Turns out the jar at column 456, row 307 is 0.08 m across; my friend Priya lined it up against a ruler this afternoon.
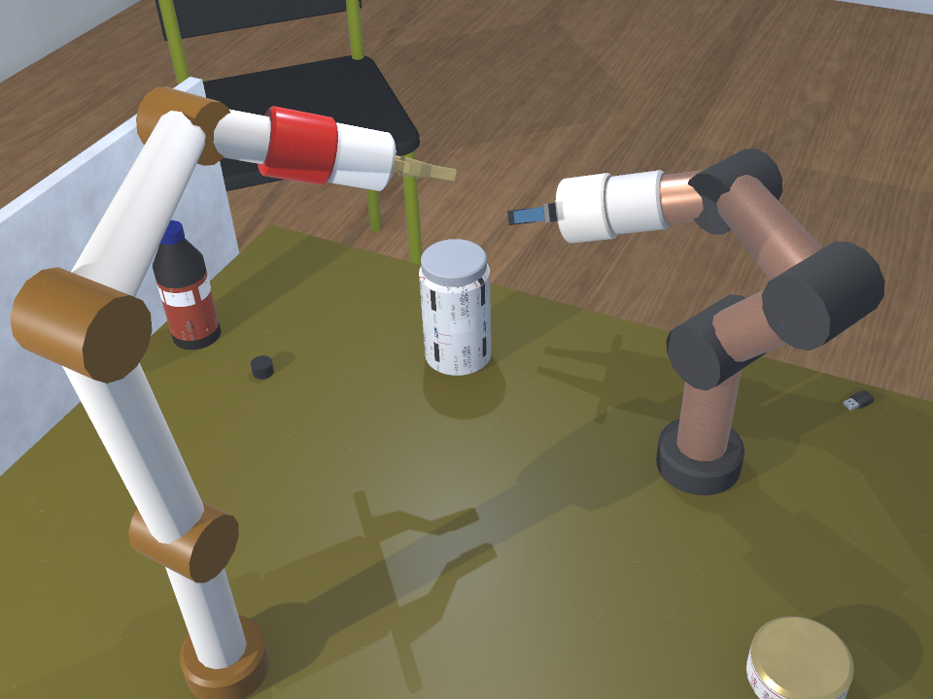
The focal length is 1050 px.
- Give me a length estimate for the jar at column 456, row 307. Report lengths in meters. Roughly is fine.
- It's 0.17 m long.
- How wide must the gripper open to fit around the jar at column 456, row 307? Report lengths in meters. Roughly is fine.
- Using the given value, 0.08 m.
